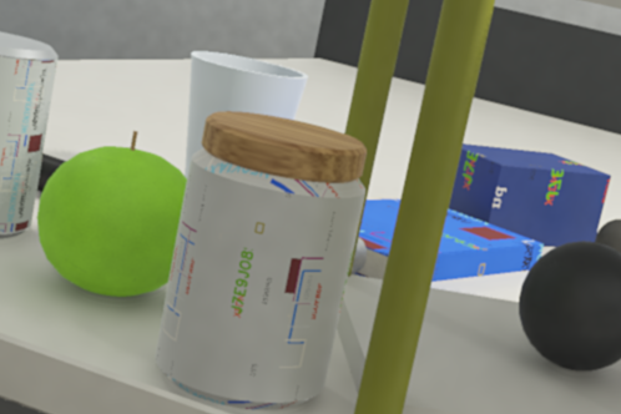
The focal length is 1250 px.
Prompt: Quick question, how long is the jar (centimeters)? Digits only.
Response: 13

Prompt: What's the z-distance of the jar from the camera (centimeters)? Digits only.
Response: 52.7

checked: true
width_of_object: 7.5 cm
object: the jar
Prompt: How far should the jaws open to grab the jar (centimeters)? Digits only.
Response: 7.5

